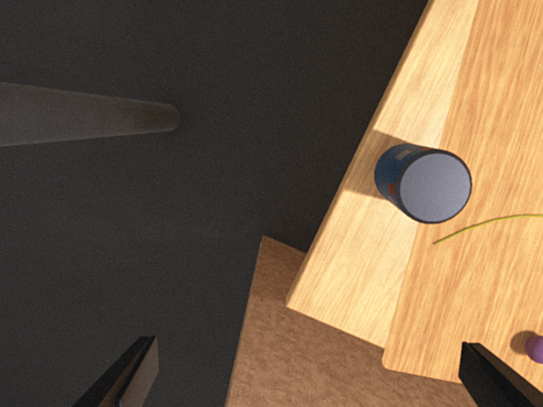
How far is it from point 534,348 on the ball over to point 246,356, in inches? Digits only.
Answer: 17.4
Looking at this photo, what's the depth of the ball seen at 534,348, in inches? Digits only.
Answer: 20.5
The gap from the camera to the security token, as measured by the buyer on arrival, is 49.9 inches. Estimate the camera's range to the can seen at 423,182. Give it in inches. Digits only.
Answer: 15.9
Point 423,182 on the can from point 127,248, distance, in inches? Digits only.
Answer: 52.4
